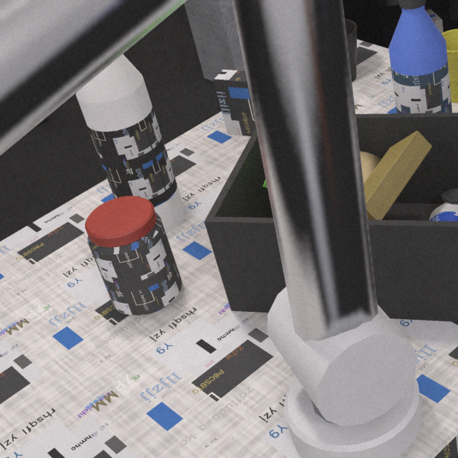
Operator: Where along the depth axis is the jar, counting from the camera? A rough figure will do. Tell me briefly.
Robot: The camera is 37 in from the jar.
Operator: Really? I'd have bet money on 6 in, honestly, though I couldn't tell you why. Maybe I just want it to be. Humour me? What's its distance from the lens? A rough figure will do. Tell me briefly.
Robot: The jar sits about 37 in away.
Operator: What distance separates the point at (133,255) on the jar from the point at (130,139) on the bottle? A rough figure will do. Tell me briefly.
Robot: Straight line: 6 in.
